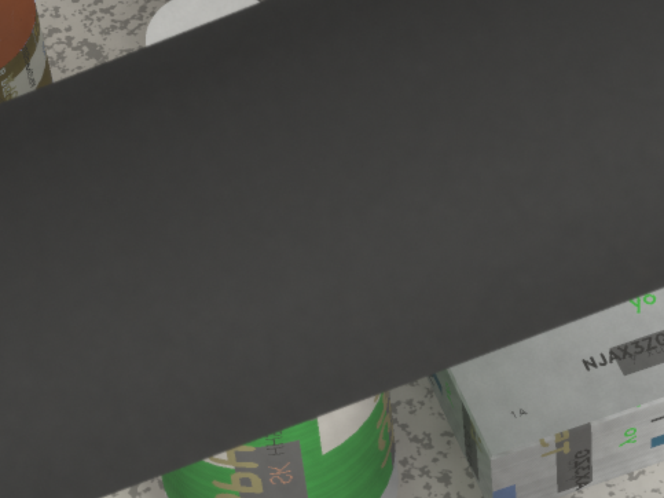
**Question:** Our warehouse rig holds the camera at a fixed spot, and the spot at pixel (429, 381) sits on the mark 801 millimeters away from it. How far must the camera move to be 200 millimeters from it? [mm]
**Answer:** 601 millimeters

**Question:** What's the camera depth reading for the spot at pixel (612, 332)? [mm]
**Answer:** approx. 774 millimeters

